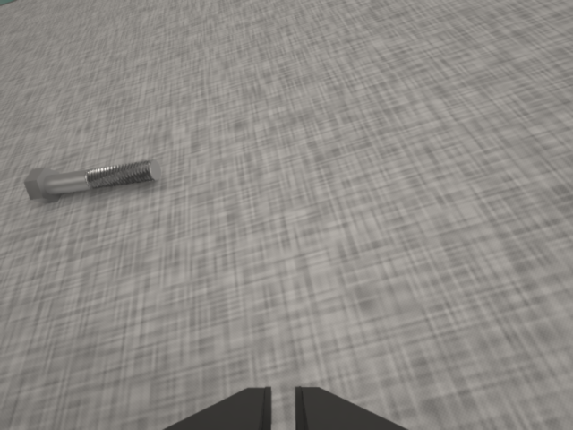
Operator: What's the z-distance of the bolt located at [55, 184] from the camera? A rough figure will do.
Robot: 9 inches
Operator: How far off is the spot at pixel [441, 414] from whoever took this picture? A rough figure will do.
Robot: 5 inches
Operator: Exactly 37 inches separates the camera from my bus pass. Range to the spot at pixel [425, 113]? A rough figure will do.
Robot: 9 inches
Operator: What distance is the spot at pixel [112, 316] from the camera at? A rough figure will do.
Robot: 7 inches
